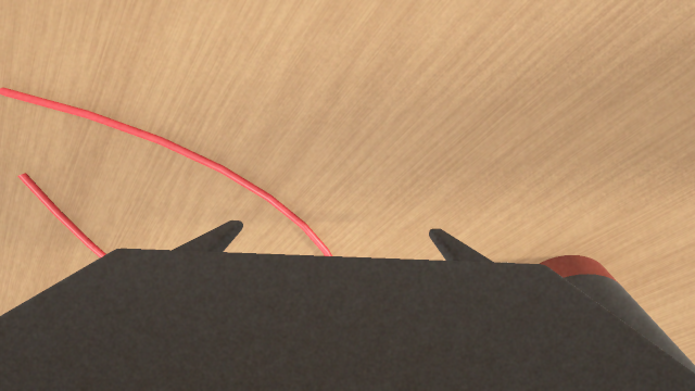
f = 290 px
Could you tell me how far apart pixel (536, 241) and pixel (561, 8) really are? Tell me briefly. approx 4.4 in
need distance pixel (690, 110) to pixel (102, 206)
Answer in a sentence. They're about 12.5 in apart.
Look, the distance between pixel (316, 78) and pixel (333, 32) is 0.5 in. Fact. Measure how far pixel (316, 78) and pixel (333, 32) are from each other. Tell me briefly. Straight line: 0.5 in.
